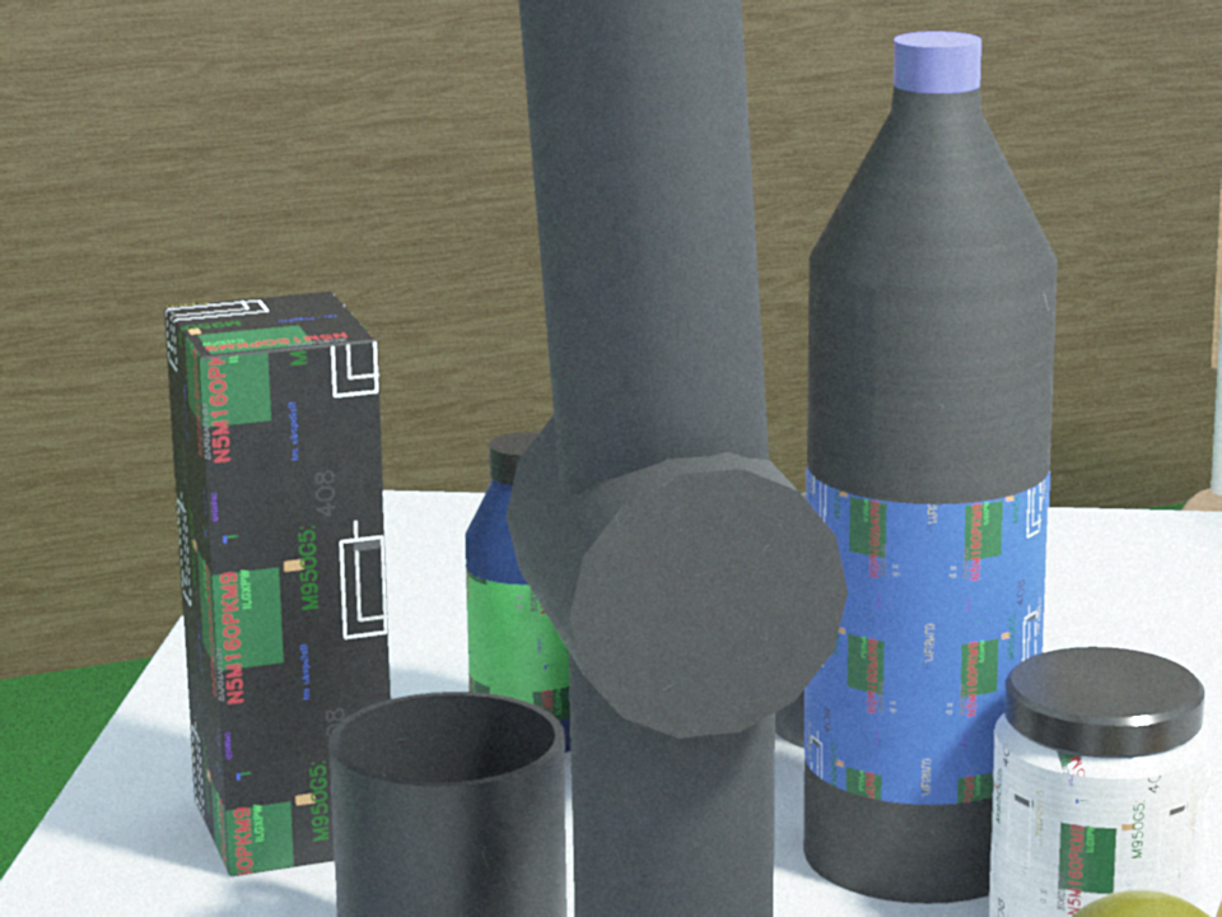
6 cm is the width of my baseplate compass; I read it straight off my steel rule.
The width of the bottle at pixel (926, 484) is 9 cm.
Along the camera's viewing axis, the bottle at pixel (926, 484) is 103 cm out.
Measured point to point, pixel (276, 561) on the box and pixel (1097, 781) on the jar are 31 cm apart.
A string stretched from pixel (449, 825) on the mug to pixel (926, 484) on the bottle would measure 21 cm.
